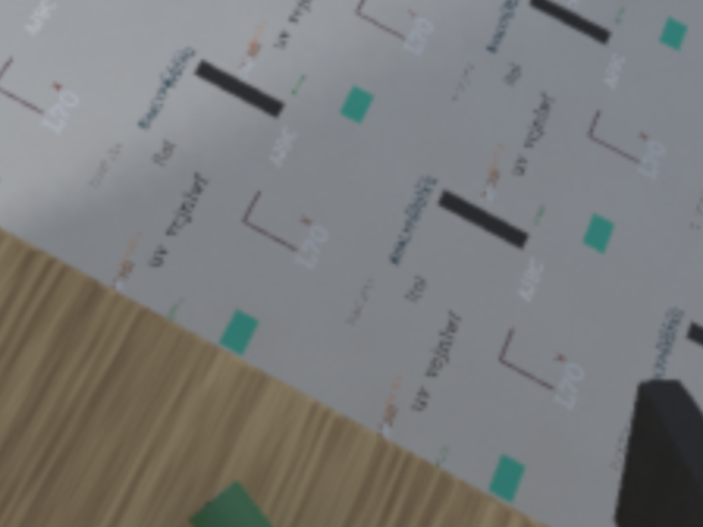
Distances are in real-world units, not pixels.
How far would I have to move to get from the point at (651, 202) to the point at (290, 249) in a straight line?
35.4 cm
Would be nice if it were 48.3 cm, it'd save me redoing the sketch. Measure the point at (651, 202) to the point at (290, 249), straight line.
35.4 cm
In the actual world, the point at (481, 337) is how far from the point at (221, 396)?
77.2 cm
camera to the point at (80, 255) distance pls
96.4 cm
